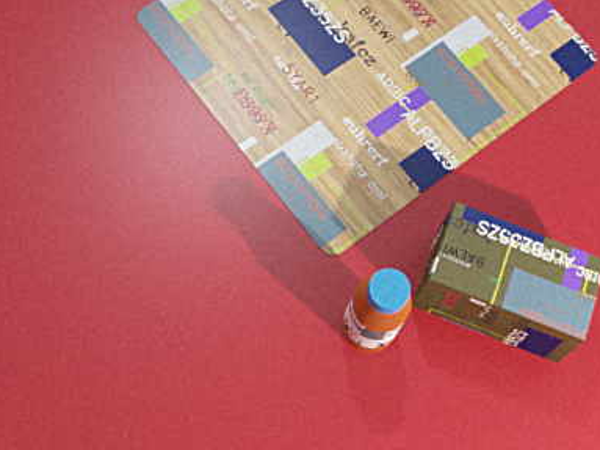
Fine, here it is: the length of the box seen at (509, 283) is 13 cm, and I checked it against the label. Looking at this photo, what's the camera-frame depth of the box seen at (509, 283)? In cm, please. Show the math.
Real size = 13.0 cm (from the question)
Opposite edges: (429, 252), (589, 314)
Size in the image = sqrt((589 - 429)**2 + (314 - 252)**2) = 172 px
Focal length ~ 1290 px
Distance = focal length * real size / size in the image = 1290 * 13.0 / 172 = 97.5 cm
